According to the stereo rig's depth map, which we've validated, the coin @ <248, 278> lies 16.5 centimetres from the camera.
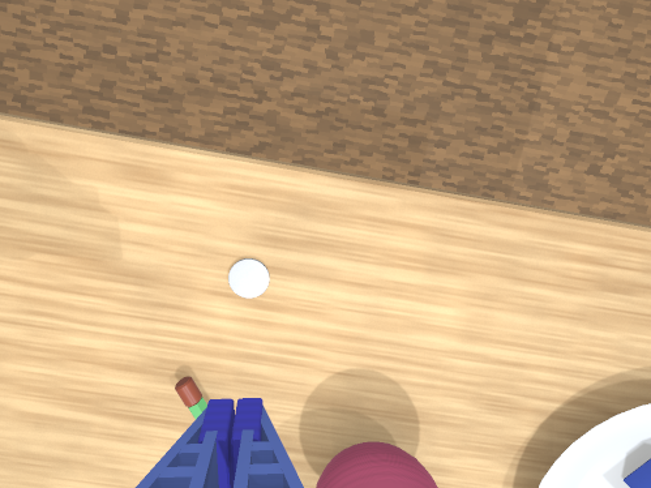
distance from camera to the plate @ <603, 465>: 19.9 centimetres
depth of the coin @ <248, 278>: 16.5 centimetres
